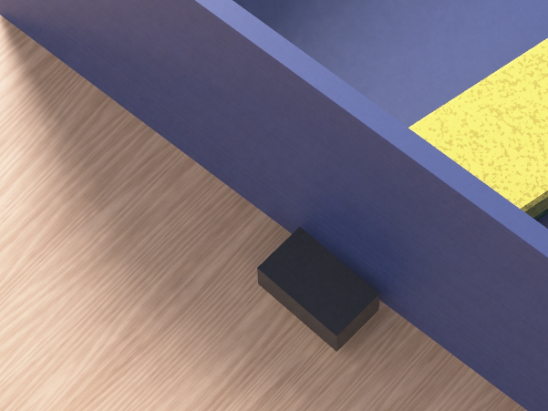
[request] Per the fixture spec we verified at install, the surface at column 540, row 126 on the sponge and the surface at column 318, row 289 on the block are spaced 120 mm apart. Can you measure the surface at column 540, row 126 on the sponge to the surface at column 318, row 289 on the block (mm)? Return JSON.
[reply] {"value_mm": 120}
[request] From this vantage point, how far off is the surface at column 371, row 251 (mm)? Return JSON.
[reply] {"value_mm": 1103}
